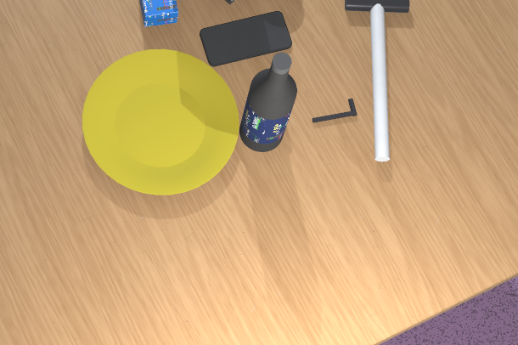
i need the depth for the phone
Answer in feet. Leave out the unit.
9.4
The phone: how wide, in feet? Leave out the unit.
0.2
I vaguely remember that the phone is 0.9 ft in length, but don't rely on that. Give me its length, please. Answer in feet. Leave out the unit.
0.5
